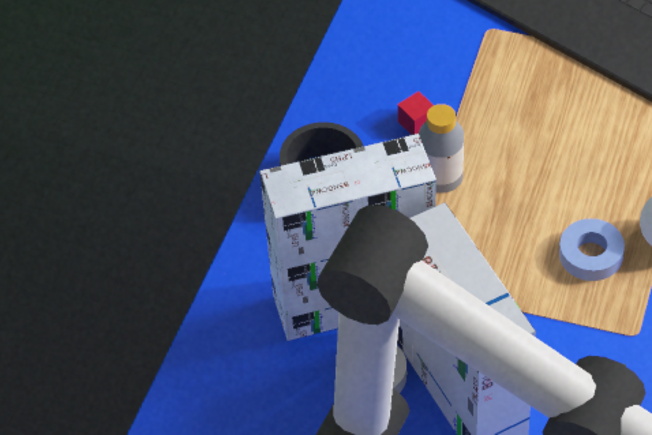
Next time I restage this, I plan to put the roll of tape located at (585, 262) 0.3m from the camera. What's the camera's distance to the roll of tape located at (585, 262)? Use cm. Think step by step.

Physical size ~ 6.7 cm
Edges: (559, 249), (624, 249)
Apparent size = 624 - 559 = 65 px
Focal length ~ 2070 px
Distance from the camera = focal length * physical size / apparent size = 2070 * 6.7 / 65 = 213.4 cm
